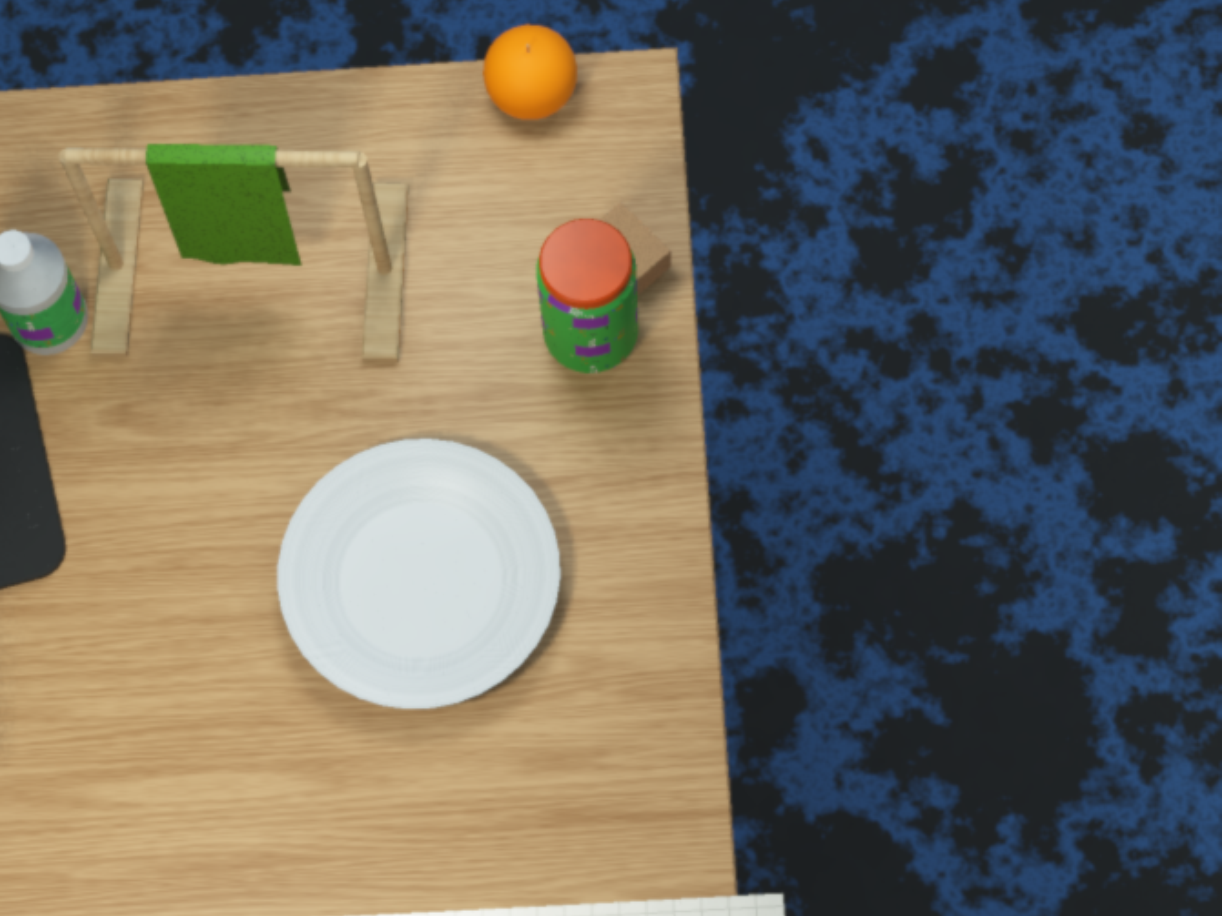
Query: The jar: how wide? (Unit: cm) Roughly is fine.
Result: 8 cm
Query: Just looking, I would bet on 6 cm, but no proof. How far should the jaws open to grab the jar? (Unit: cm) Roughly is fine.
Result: 8 cm
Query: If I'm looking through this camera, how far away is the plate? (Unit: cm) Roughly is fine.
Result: 226 cm
